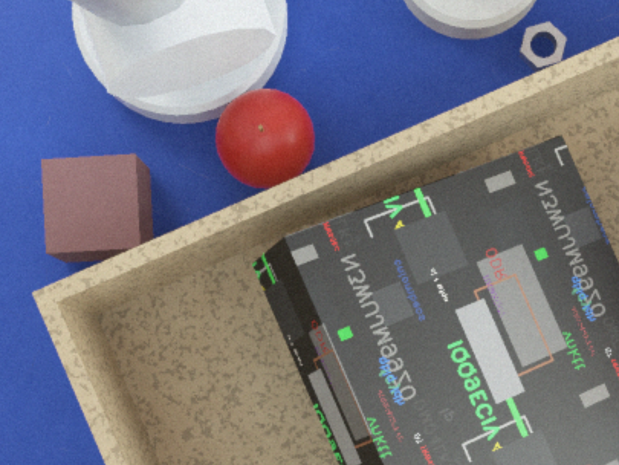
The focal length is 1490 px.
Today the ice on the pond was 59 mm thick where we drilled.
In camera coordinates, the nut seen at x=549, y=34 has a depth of 936 mm.
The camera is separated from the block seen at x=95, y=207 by 890 mm.
